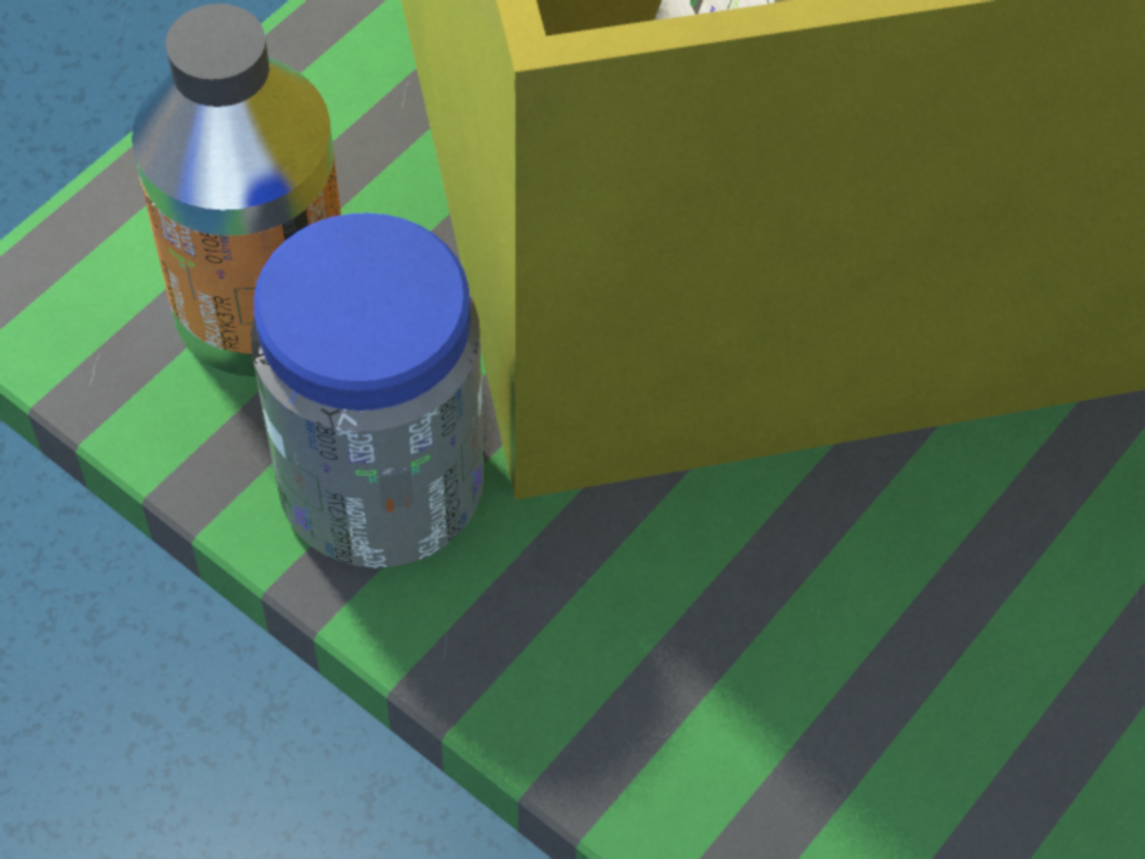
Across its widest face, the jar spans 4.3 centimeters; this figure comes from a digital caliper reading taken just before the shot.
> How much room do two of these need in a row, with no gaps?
8.6 centimeters.
